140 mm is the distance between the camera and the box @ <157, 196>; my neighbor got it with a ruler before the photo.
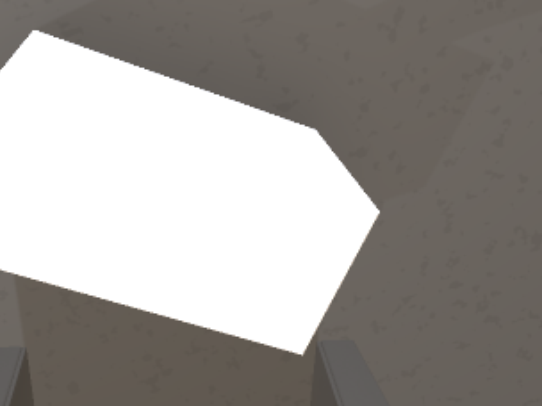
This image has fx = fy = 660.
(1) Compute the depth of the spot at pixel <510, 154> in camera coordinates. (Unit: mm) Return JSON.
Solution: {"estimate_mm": 221}
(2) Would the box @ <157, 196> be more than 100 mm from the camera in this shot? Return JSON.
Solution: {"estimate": true}
